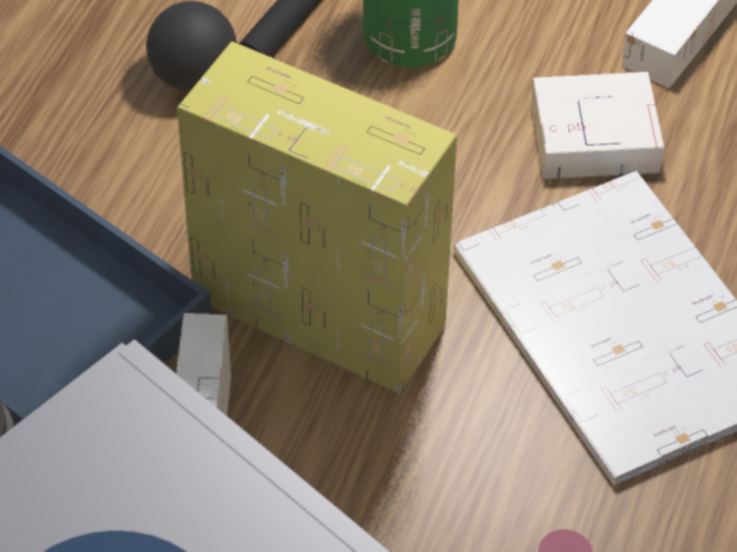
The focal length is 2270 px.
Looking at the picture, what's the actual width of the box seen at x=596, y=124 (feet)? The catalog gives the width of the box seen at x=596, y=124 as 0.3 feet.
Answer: 0.3 feet
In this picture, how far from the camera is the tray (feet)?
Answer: 5.4 feet
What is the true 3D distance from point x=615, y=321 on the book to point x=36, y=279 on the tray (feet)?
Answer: 1.4 feet
